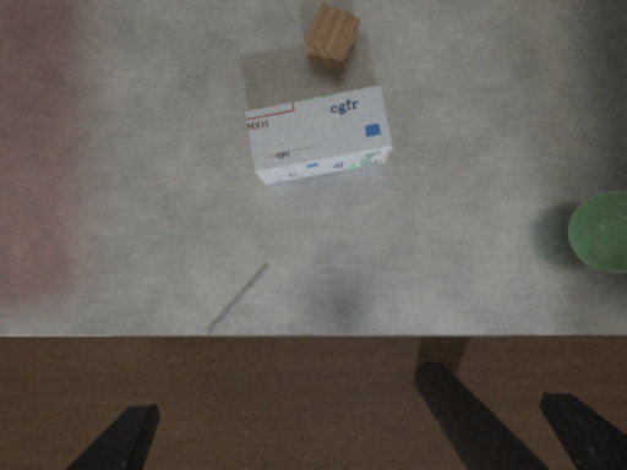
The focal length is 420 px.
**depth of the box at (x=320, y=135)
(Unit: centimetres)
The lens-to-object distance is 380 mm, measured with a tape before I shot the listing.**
38

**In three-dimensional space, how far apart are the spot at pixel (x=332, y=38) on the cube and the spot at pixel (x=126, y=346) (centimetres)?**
109.6

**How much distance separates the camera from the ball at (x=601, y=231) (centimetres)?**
36.3

